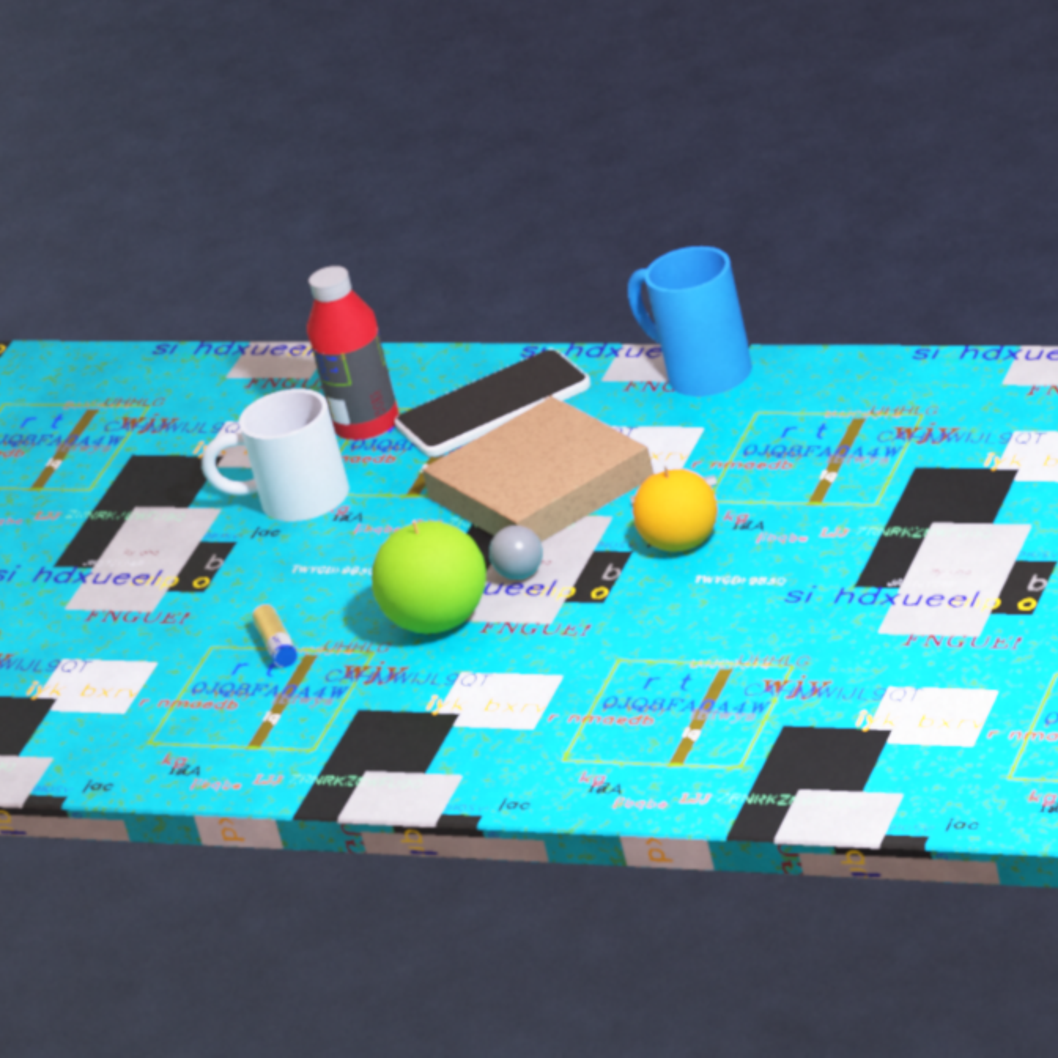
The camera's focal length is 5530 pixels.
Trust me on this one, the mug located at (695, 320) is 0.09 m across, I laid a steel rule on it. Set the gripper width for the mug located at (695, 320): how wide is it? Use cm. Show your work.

True size = 9.0 cm, as given
No estimate is needed, so the answer is 9.0 cm.
